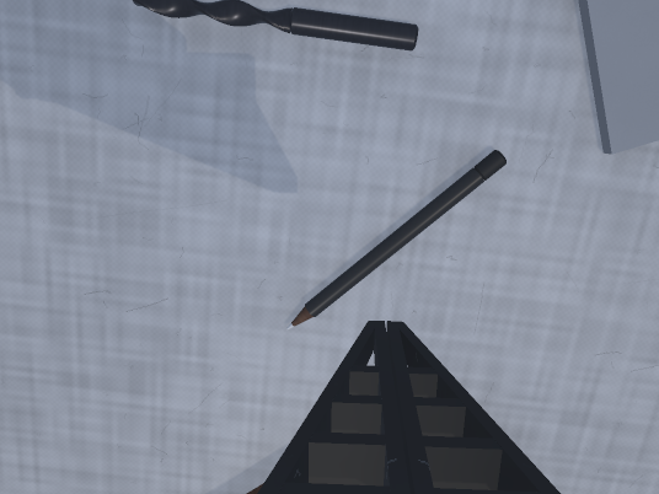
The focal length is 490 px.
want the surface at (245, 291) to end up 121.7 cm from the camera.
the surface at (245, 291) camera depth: 23.9 cm
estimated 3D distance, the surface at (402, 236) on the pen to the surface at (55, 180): 16 cm
